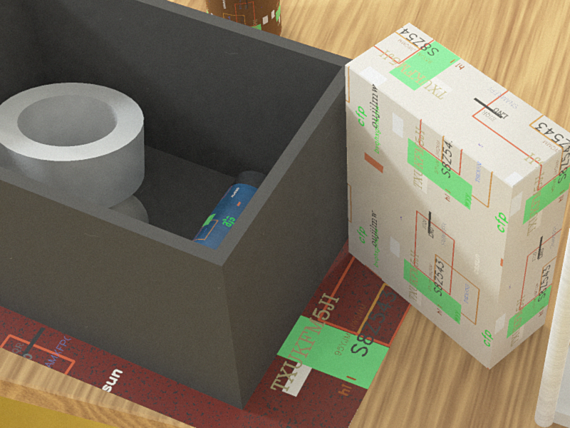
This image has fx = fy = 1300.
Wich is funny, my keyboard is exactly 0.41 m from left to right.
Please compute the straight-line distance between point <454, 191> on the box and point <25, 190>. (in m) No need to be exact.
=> 0.28 m
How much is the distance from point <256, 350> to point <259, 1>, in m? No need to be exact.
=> 0.35 m
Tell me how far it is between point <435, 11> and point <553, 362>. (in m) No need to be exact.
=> 0.45 m
